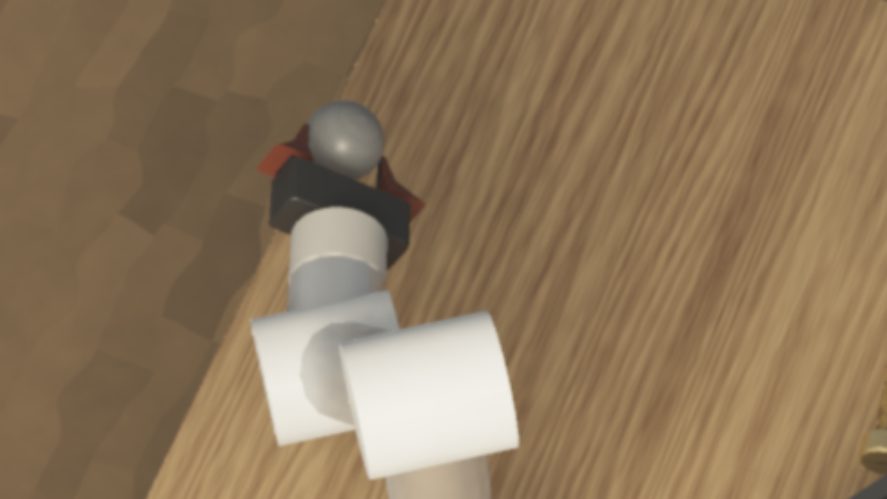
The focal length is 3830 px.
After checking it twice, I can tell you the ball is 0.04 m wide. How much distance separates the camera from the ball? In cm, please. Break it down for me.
True size ≈ 4.0 cm (your figure)
Opposite edges: (309, 139), (383, 139)
Size in the image = 383 − 309 = 74 px
Depth = focal length × true size / size in the image = 3830 × 4.0 / 74 = 207.0 cm
